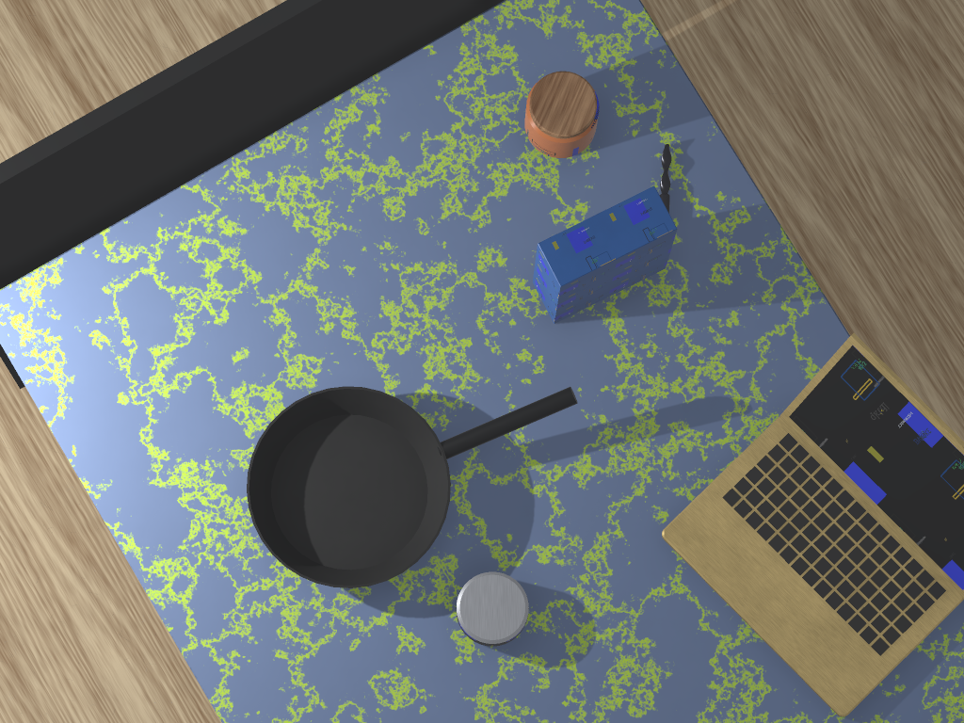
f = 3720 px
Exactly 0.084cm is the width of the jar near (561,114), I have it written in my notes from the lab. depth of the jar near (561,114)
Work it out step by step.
0.084cm can't be right, so I'll go by the picture.
Physical span ≈ 8.3 cm
Opposite edges: (526, 110), (596, 118)
Span in the image = √((596 - 526)² + (118 - 110)²) = 70 px
Depth = focal length · physical span / span in the image = 3720 · 8.3 / 70 = 441.1 cm
